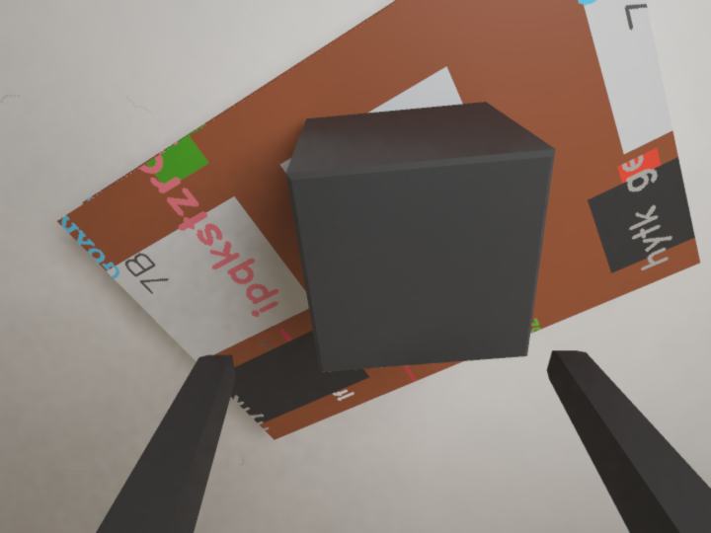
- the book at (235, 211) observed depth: 170mm
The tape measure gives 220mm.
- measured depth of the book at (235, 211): 220mm
